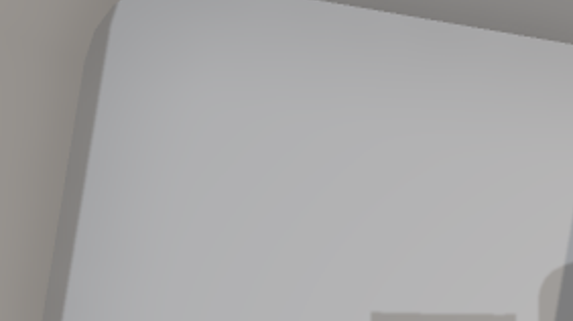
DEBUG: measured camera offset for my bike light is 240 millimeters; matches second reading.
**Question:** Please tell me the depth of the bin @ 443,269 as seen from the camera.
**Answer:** 289 millimeters

